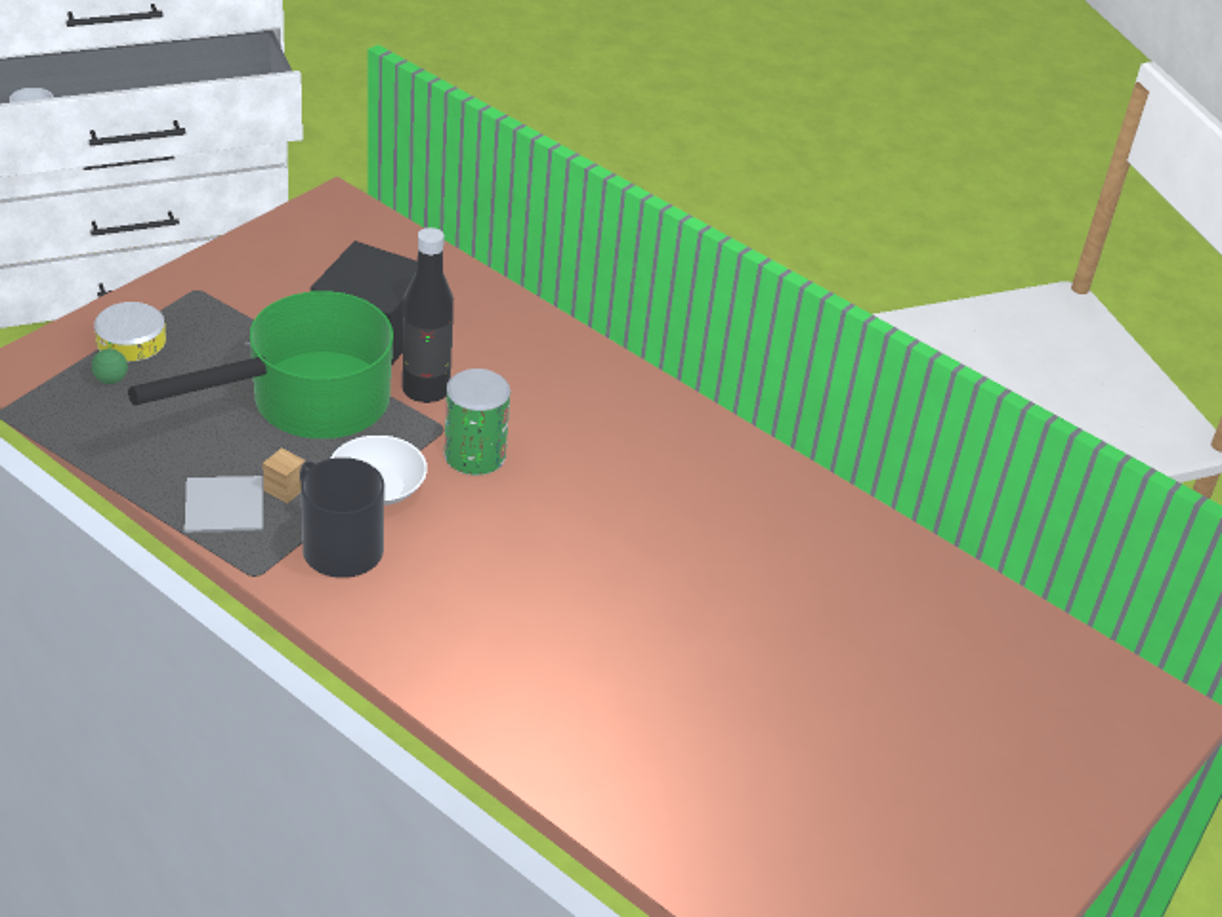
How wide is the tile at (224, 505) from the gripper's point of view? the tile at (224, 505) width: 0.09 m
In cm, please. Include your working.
Actual span ≈ 9.0 cm (from the question)
Answer: 9.0 cm
